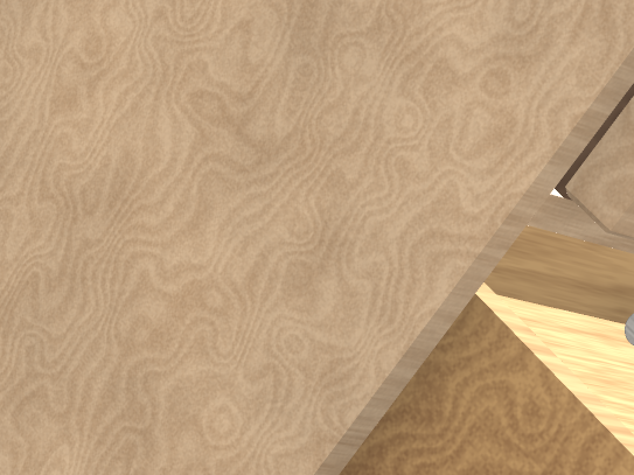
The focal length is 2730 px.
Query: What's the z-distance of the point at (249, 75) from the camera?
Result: 49.1 cm
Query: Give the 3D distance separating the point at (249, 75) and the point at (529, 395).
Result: 7.9 cm
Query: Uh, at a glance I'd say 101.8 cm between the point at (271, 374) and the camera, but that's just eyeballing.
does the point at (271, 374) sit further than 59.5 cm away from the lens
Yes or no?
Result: no
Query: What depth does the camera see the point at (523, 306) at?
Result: 72 cm
